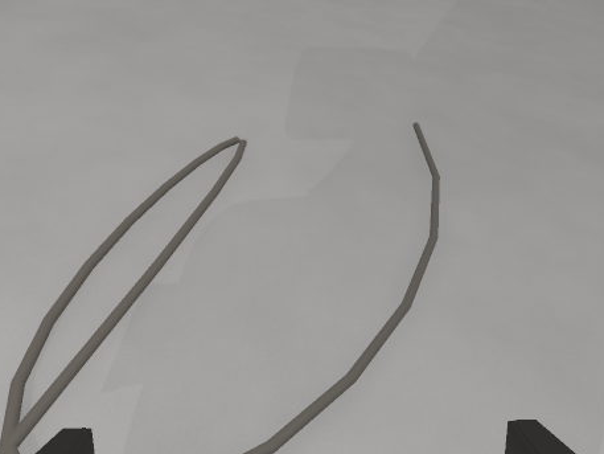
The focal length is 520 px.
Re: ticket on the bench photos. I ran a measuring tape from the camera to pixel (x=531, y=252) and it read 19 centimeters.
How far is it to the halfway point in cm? 9.5
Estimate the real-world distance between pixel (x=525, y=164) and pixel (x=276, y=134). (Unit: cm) 11.8
